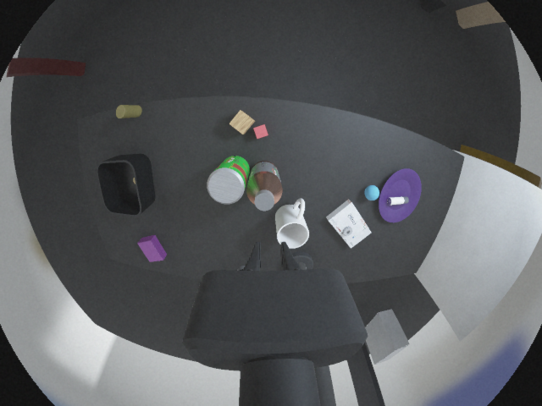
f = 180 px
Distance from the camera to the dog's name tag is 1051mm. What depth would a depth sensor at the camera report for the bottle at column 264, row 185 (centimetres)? The bottle at column 264, row 185 has a depth from the camera of 29.4 cm.
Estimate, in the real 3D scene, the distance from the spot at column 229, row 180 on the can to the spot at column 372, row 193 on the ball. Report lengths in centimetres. A string stretched from the spot at column 229, row 180 on the can to the spot at column 372, row 193 on the ball would measure 33.9 cm.
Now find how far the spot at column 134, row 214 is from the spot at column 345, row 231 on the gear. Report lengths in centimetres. The distance from the spot at column 345, row 231 on the gear to the spot at column 134, row 214 is 55.4 cm.
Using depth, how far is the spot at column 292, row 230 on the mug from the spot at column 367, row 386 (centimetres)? Measured point to point, the spot at column 292, row 230 on the mug and the spot at column 367, row 386 are 203.4 cm apart.
